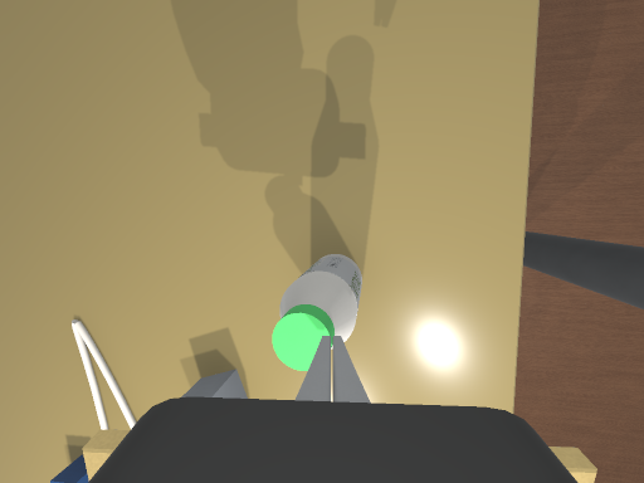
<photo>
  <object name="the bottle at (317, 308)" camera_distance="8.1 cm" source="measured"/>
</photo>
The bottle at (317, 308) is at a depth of 8.1 cm.
